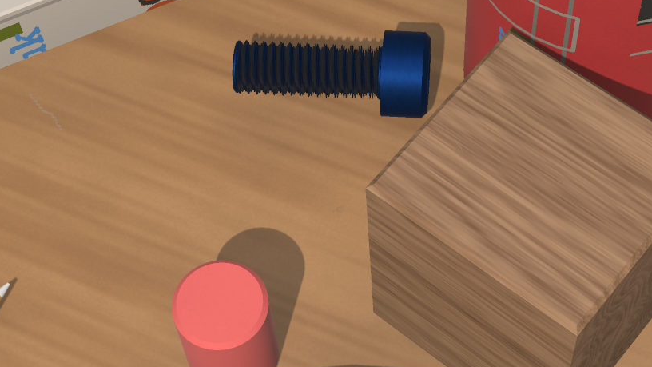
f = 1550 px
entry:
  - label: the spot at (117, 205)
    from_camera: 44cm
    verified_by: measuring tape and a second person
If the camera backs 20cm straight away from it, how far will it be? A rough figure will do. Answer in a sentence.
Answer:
That comes to 64cm.
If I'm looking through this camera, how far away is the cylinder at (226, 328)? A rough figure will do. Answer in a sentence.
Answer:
The depth of the cylinder at (226, 328) is 38cm.
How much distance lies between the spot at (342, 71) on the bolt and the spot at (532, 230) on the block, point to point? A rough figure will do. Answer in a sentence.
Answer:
Between the spot at (342, 71) on the bolt and the spot at (532, 230) on the block, the distance is 11cm.
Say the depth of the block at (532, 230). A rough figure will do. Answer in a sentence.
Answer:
In camera coordinates, the block at (532, 230) has a depth of 35cm.
